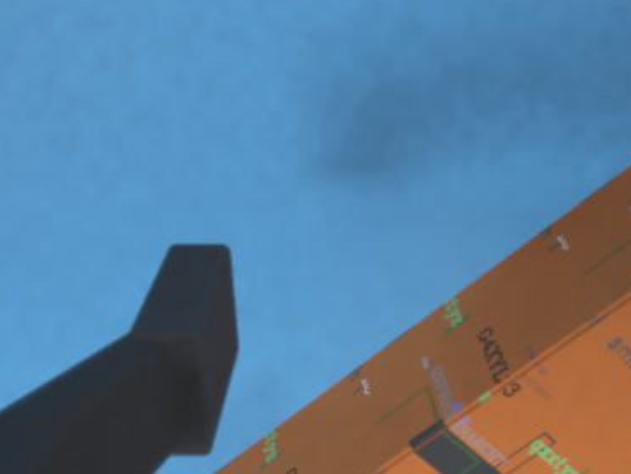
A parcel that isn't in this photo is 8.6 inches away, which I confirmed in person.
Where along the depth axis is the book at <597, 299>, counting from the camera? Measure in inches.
7.4
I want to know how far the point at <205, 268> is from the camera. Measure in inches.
5.5
